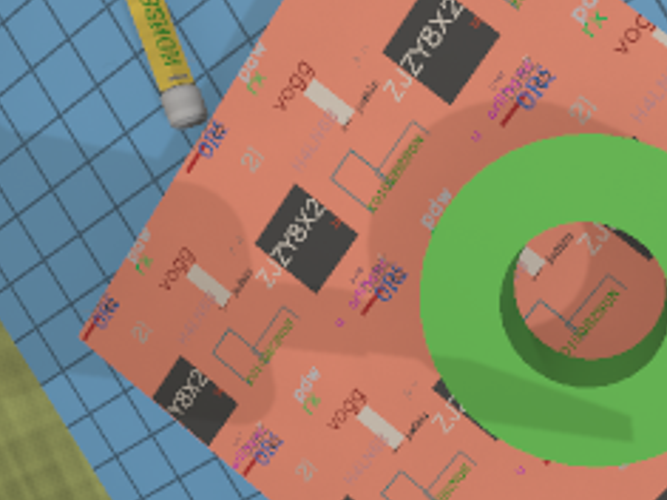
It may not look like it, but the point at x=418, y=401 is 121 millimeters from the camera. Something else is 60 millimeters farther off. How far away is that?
181 millimeters
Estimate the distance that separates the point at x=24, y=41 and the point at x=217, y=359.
70 millimeters
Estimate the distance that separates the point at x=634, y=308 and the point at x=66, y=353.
111 millimeters
